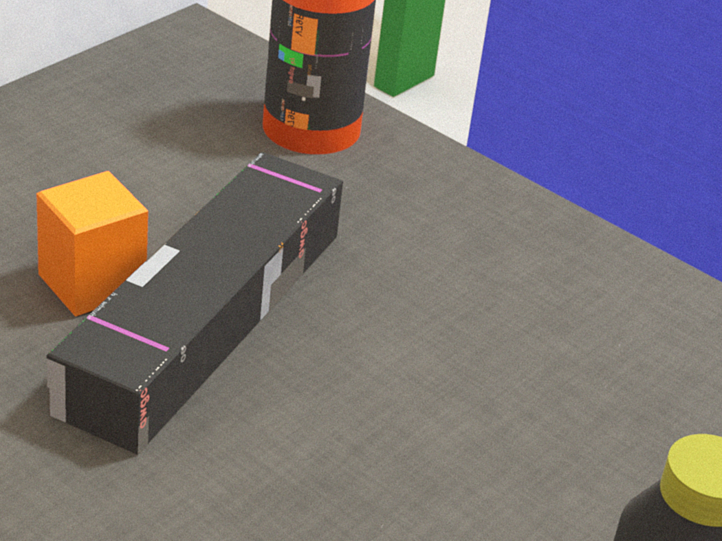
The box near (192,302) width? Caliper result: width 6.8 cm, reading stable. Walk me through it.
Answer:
Physical size ≈ 6.8 cm (your figure)
Answer: 6.8 cm
